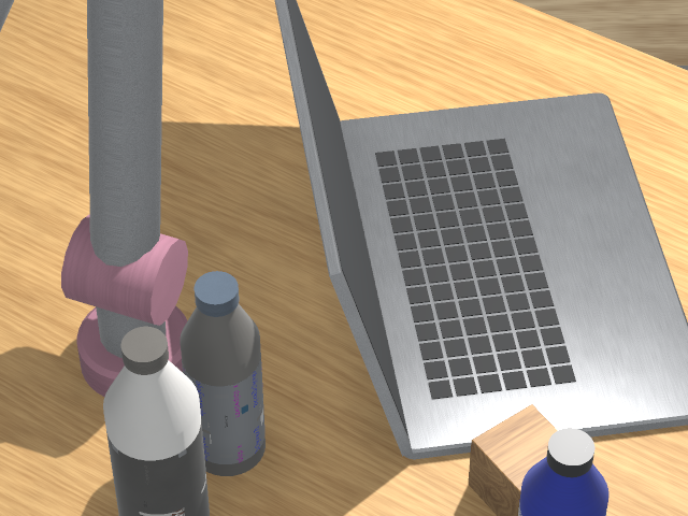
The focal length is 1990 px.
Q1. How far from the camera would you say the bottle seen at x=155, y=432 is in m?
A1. 1.3

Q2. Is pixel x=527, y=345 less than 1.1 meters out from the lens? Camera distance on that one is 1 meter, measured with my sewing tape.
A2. Yes.

